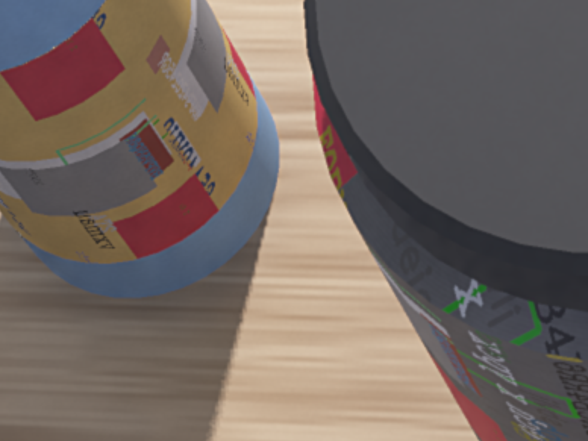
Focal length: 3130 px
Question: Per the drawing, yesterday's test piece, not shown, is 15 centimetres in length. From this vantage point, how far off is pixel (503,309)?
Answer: 37.6 centimetres.

